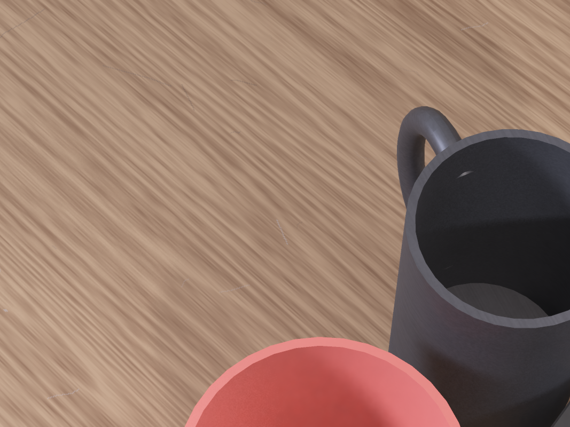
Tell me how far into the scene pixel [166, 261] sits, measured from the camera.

approximately 58.8 cm

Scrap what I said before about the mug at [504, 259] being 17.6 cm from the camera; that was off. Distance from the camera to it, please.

approximately 55.8 cm

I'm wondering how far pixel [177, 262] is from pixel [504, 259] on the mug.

approximately 12.5 cm

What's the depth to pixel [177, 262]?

approximately 58.8 cm

